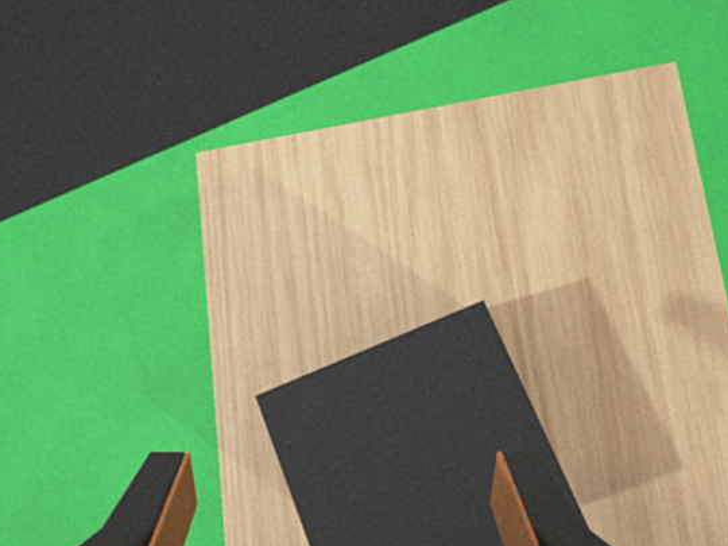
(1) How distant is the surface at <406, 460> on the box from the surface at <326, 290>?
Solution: 13.7 cm
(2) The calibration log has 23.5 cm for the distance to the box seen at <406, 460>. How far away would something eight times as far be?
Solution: 188 cm
